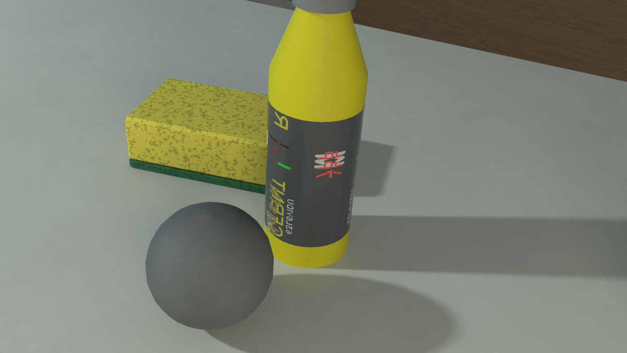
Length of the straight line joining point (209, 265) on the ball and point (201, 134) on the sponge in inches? 5.5
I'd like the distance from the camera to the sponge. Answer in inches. 16
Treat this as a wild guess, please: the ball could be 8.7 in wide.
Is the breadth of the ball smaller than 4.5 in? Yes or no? yes
